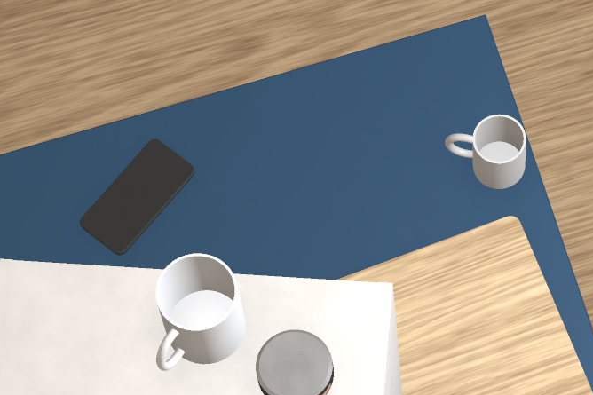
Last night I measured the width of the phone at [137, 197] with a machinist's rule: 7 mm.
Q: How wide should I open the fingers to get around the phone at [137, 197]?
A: 7 mm can't be right. It looks like about 7 cm.
